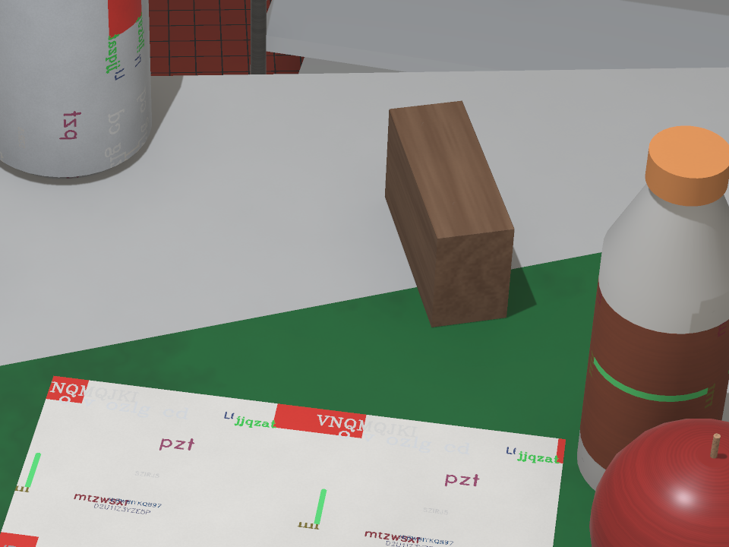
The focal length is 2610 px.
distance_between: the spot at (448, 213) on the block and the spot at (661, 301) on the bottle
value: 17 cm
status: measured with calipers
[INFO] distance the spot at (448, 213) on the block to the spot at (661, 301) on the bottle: 17 cm
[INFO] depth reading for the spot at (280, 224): 130.6 cm
